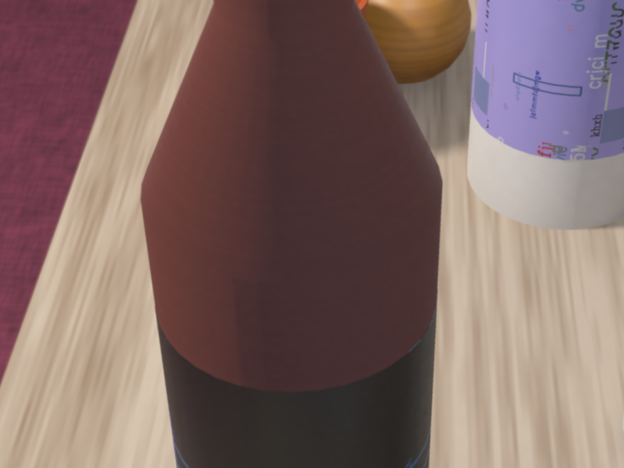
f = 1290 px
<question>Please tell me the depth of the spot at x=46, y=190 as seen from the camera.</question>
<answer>~167.4 centimeters.</answer>
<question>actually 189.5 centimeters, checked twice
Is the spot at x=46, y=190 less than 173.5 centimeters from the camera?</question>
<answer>Nope.</answer>
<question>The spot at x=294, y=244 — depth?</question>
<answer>~33.2 centimeters.</answer>
